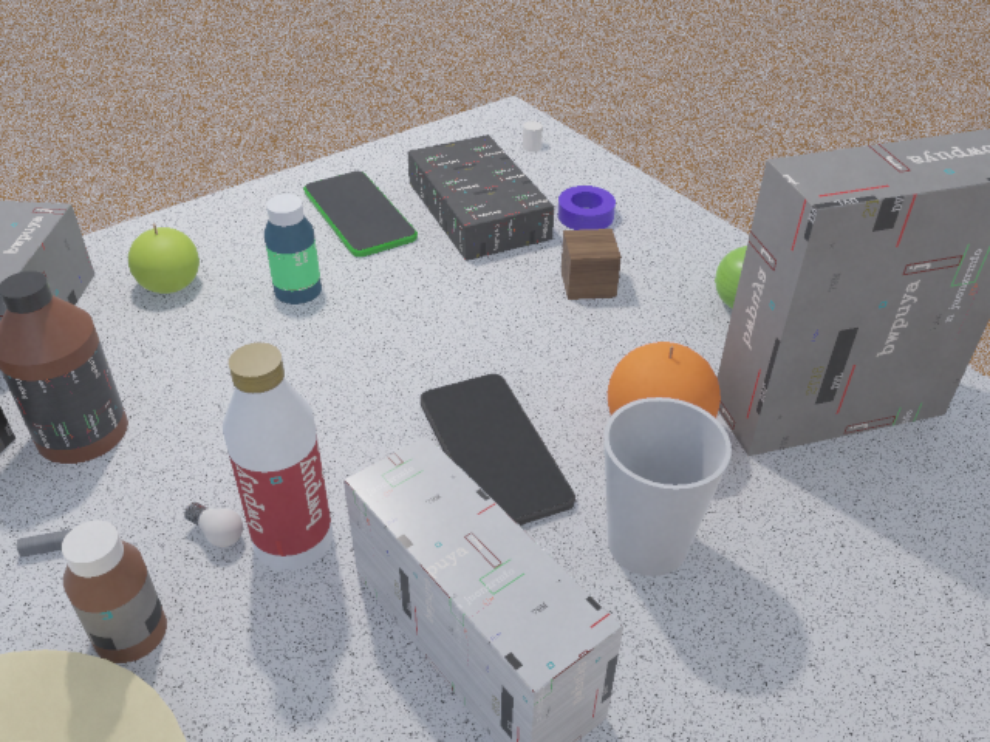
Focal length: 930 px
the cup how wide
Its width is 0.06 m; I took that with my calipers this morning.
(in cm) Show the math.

Physical size = 6.0 cm (your figure)
No estimate is needed, so the answer is 6.0 cm.
